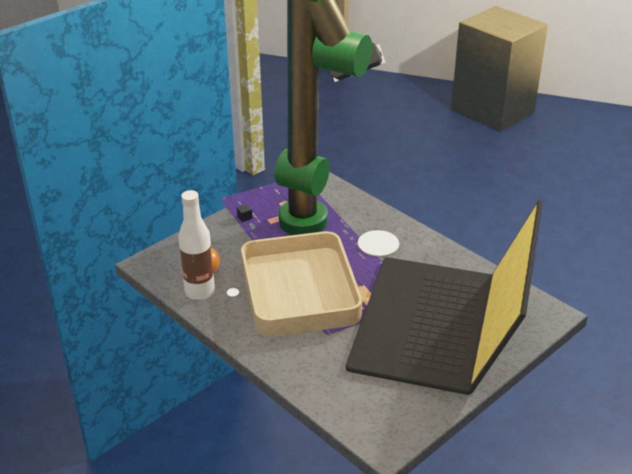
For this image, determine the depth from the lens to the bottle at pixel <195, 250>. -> 1.77 m
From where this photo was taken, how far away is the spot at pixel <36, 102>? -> 2.02 m
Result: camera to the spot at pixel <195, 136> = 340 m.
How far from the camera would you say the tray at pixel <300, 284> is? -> 1.88 m
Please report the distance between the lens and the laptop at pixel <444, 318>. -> 1.78 m
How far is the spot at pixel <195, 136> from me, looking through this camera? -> About 2.39 m, going by the photo. Is 340 m a typo?
